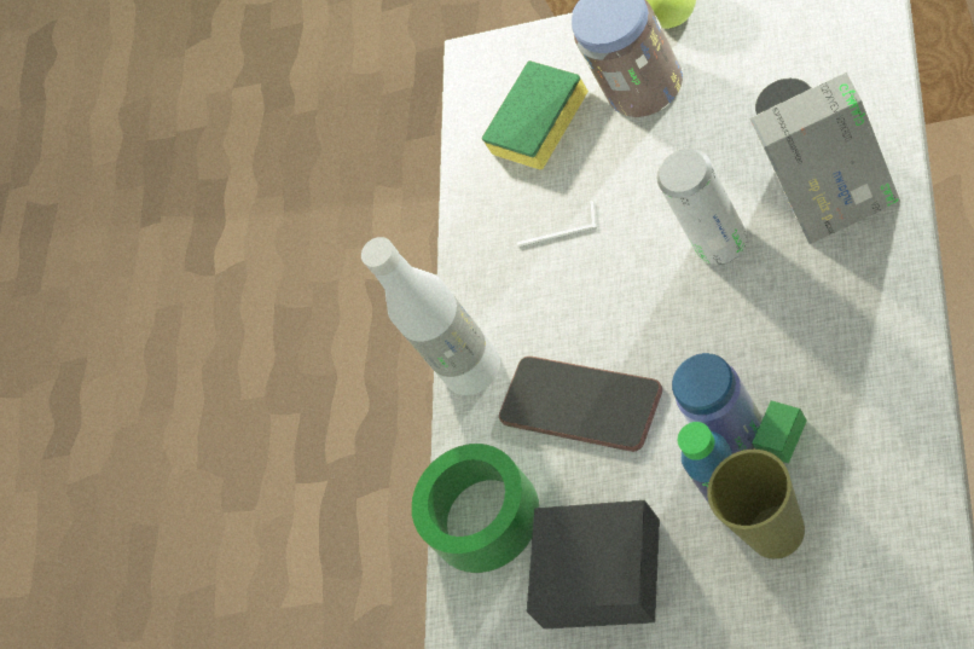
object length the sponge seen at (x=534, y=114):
0.11 m
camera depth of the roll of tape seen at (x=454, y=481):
1.9 m
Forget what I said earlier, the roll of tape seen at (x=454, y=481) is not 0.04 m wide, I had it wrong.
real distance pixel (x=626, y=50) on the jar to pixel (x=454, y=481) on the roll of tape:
0.45 m
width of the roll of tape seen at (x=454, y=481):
0.12 m
